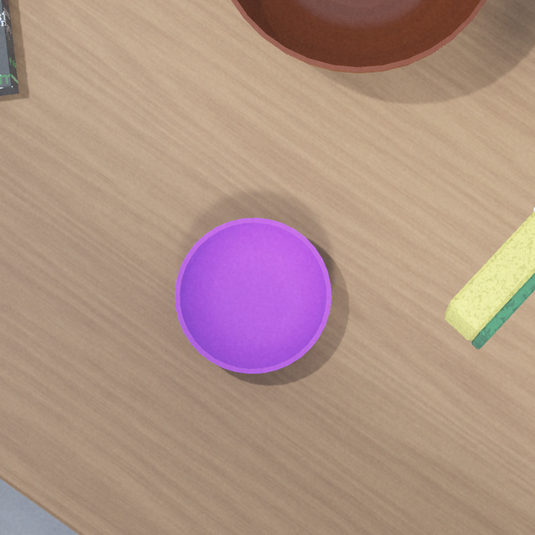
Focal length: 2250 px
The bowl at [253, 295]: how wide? 9.7 cm.
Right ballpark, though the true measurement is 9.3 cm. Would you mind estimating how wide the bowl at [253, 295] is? 9.3 cm.
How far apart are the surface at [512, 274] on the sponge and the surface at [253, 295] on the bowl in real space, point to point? 33.1 cm.
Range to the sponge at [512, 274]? 107.2 cm.
